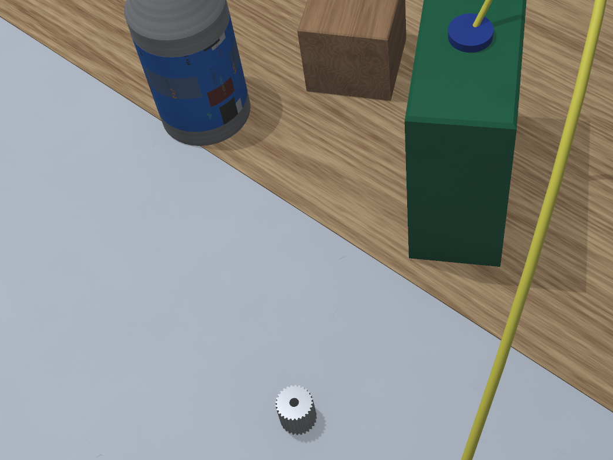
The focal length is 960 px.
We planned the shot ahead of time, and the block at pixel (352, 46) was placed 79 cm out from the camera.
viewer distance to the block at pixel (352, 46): 79 cm
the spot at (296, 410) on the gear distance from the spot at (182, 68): 28 cm
